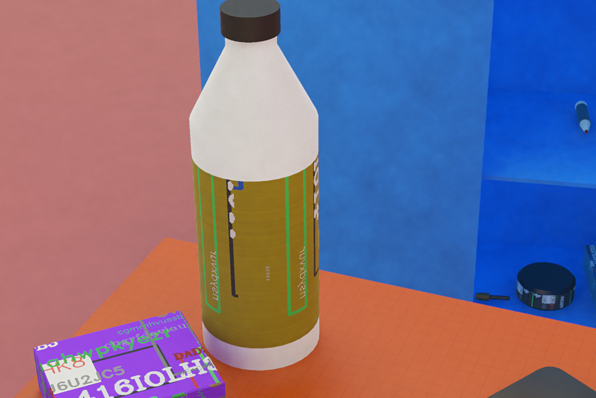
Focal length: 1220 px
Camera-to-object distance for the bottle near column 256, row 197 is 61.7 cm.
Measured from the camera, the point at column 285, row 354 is 67.1 cm away.
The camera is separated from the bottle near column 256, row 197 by 61.7 cm.
